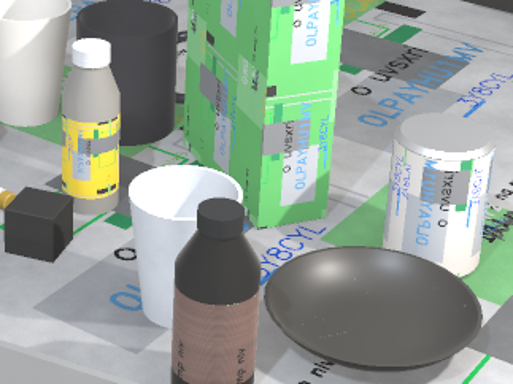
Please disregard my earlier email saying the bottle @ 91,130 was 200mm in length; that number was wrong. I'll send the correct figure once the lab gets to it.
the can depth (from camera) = 1059mm
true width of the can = 71mm
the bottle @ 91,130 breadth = 44mm
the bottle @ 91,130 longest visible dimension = 146mm
